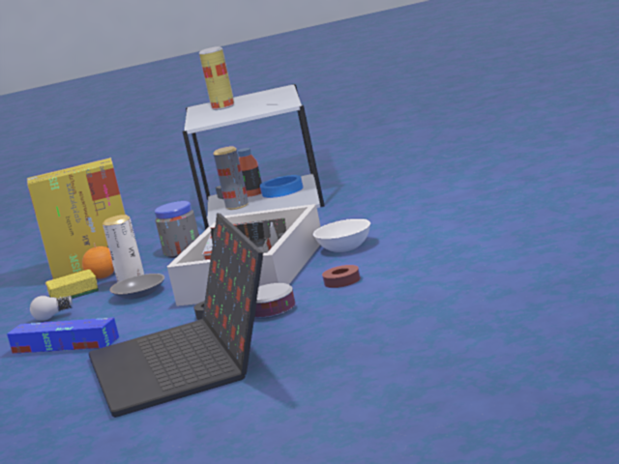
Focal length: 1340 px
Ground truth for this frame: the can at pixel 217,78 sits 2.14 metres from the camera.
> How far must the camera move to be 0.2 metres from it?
1.94 metres
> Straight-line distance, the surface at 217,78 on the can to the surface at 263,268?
0.54 metres
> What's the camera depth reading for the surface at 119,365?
1.54 metres
